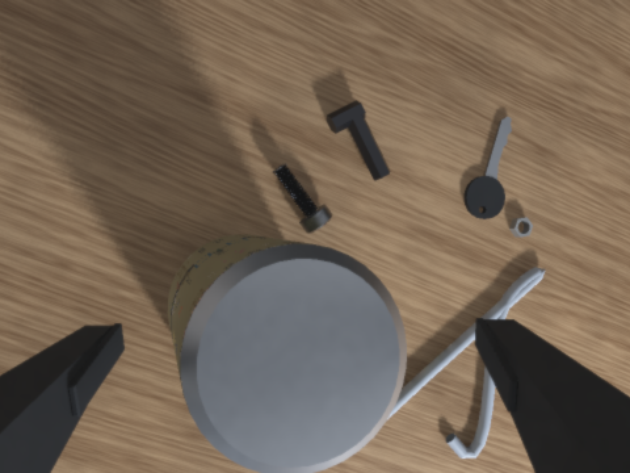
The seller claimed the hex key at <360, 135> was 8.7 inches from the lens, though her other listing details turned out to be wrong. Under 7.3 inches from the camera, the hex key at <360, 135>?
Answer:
No.
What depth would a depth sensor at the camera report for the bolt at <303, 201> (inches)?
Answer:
11.2 inches.
